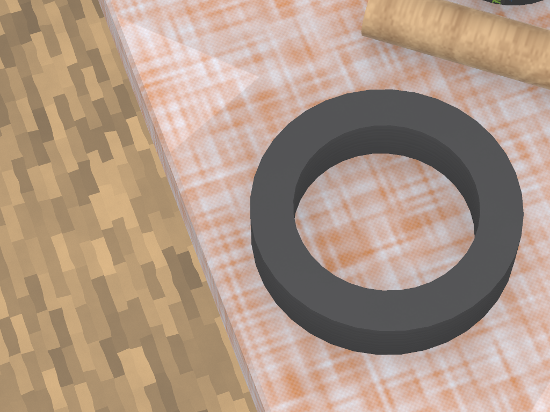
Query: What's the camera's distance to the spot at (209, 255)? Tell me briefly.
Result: Around 731 millimeters.
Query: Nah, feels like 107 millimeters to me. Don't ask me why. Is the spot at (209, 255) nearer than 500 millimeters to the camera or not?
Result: nope
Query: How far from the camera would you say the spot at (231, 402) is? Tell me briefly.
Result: 1435 millimeters.
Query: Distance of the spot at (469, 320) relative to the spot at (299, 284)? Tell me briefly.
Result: I'd say 70 millimeters.
